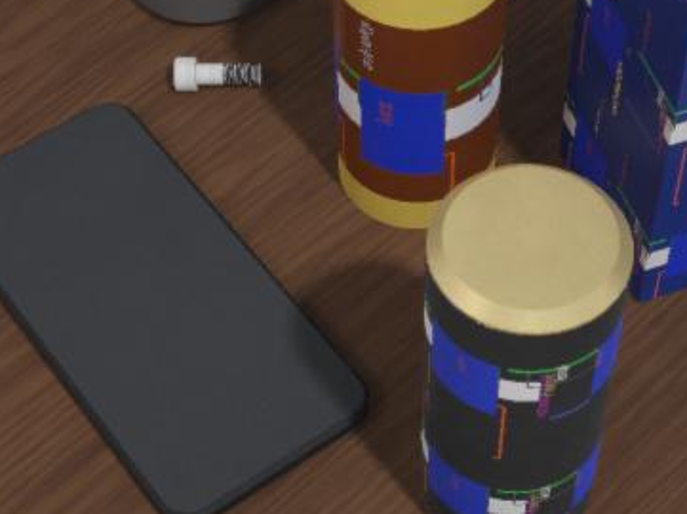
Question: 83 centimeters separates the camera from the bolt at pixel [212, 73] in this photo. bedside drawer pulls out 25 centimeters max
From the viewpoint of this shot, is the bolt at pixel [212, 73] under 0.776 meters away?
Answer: no

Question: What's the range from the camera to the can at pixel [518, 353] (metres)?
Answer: The distance from the camera to the can at pixel [518, 353] is 0.577 meters.

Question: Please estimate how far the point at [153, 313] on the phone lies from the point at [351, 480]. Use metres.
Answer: From the point at [153, 313] on the phone to the point at [351, 480] it is 0.11 meters.

